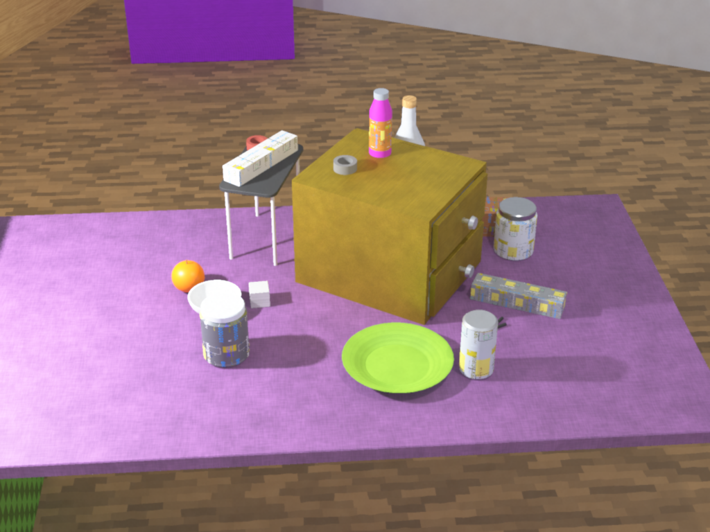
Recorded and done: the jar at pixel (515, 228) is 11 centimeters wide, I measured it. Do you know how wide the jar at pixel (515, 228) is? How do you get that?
Actual size ~ 11.0 cm (as stated)
Answer: 11.0 cm
